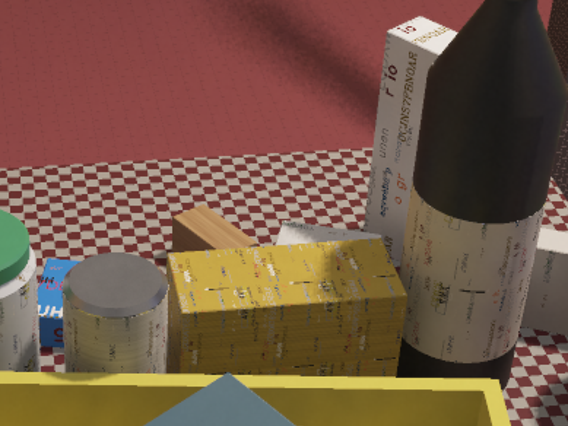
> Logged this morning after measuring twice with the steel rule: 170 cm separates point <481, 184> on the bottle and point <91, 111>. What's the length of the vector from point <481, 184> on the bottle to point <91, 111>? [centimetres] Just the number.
170
